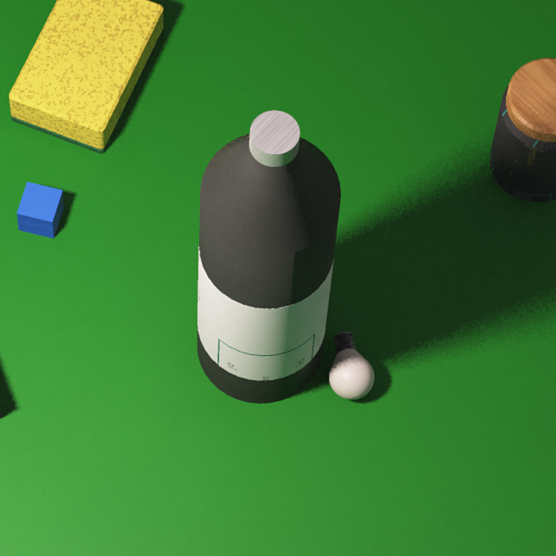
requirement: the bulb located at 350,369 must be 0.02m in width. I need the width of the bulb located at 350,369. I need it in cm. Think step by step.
Distance ≈ 192.1 cm
Opposite edges: (332, 365), (371, 365)
Size in the image = 371 - 332 = 39 px
Focal length ≈ 2800 px
Actual size = distance * size in the image / focal length = 192.1 * 39 / 2800 = 2.7 cm
